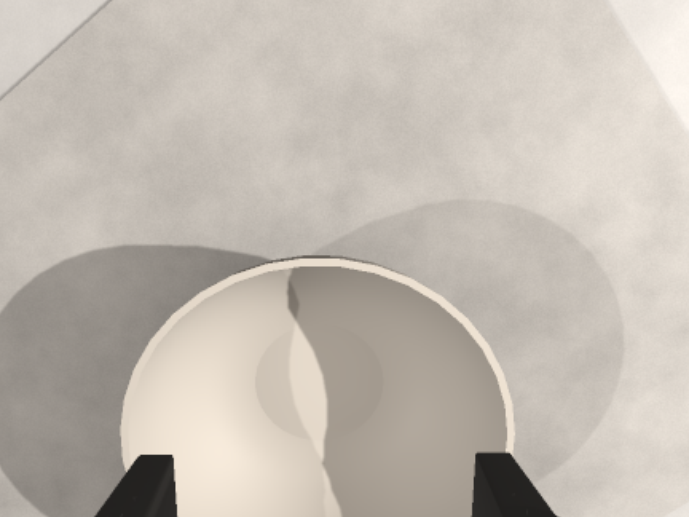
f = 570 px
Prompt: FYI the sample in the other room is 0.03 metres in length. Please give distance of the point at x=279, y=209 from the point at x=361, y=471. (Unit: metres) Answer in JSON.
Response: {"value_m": 0.14}

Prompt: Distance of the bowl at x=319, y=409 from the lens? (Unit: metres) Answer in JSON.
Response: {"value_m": 0.29}

